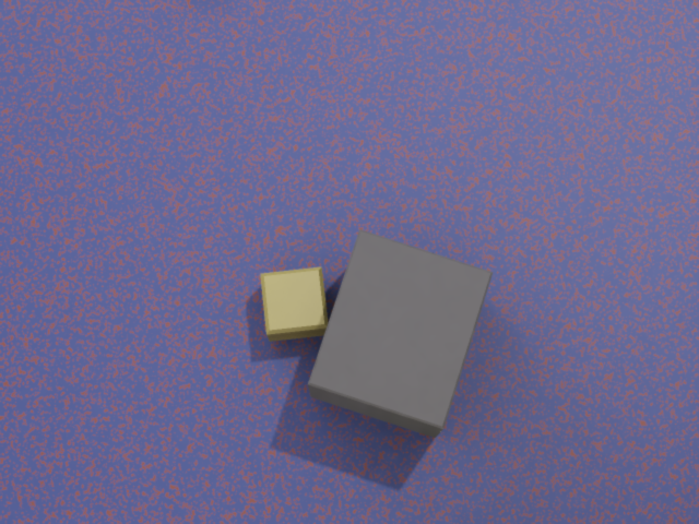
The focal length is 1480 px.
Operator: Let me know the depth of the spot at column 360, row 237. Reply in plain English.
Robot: Close to 542 millimetres.
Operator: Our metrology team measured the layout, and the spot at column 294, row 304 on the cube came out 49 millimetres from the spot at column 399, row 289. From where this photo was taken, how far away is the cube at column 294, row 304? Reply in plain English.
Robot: It's 572 millimetres away.
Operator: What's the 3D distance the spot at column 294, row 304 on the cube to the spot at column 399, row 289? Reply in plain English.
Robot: It's 49 millimetres.
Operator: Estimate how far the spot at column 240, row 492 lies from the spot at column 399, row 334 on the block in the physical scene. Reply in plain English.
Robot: Straight line: 98 millimetres.
